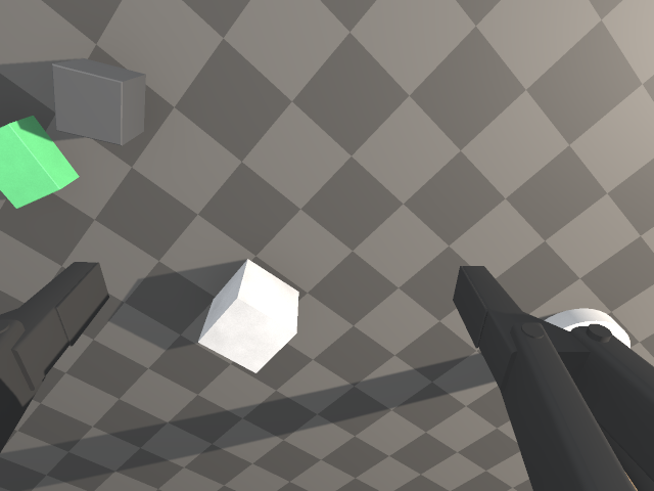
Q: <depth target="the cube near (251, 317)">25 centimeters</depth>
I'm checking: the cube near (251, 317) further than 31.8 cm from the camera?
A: No.
